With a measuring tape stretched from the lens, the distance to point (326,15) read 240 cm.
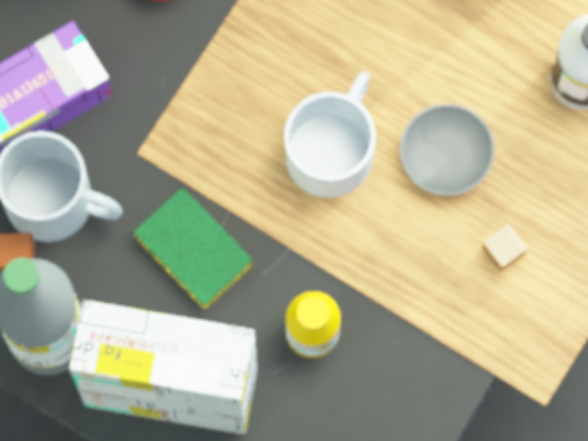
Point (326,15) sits 240 cm from the camera.
